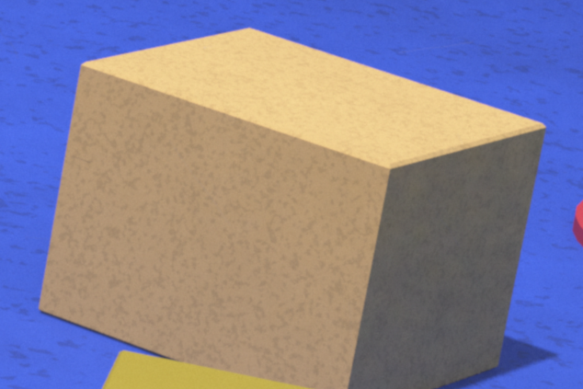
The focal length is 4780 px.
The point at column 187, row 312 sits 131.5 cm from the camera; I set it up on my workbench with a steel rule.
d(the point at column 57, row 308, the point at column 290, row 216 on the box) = 8.3 cm
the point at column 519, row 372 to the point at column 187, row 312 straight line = 11 cm
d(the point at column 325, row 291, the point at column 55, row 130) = 25.9 cm
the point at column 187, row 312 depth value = 131.5 cm
